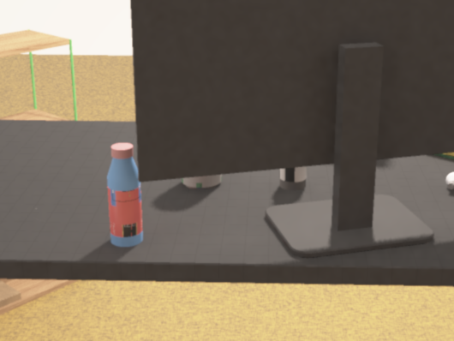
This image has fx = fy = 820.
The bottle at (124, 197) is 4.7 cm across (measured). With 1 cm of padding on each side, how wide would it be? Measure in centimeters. 6.7 cm
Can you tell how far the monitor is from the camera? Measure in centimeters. 122 cm
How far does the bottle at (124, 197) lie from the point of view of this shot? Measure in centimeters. 122.2 cm
